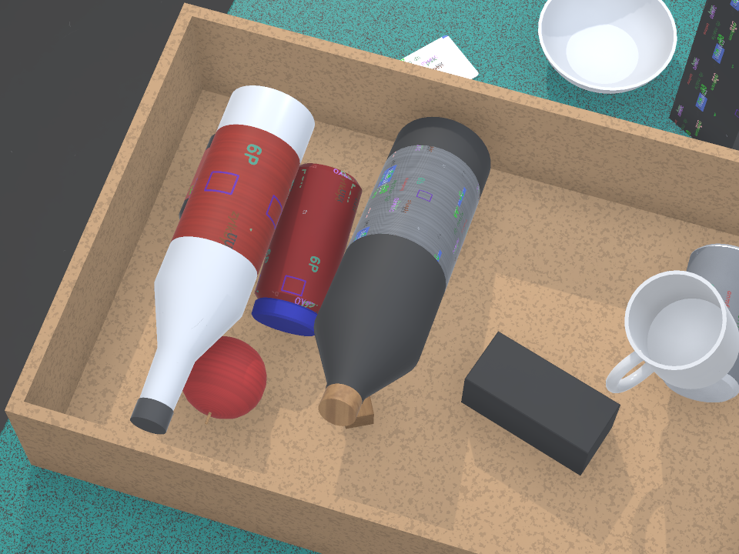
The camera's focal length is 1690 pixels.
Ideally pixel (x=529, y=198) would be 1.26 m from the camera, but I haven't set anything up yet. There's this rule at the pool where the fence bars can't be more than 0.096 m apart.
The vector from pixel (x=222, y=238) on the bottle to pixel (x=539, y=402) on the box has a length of 0.29 m.
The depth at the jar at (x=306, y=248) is 1.41 m.
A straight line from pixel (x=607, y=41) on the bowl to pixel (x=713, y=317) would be 0.34 m long.
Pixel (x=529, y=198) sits 1.52 m from the camera.
